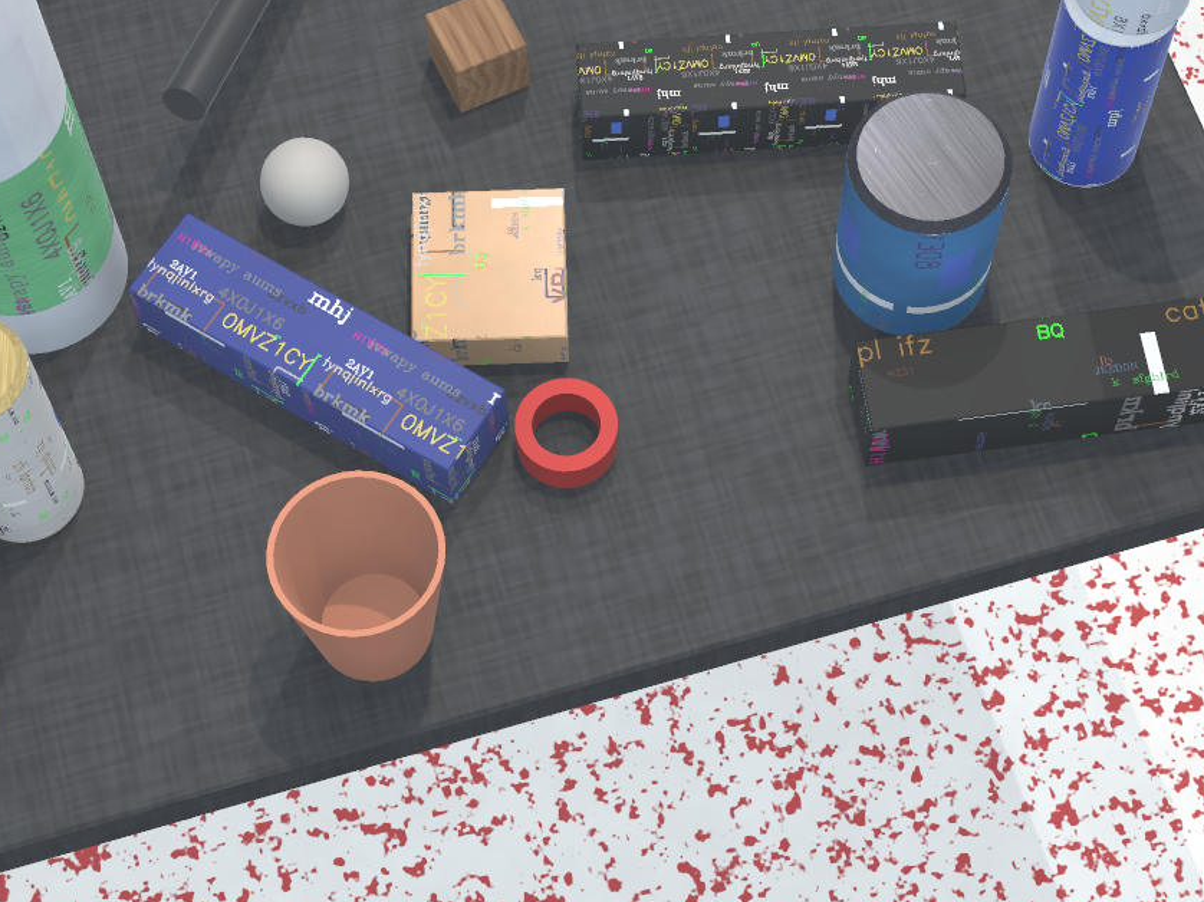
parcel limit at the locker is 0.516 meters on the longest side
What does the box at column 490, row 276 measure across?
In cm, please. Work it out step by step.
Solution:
Depth ≈ 127.0 cm
Opposite edges: (412, 279), (565, 275)
Span in pixels = √((565 - 412)² + (279 - 275)²) = 153 px
Focal length ≈ 2690 px
True span = depth · span in pixels / focal length = 127.0 · 153 / 2690 = 7.2 cm
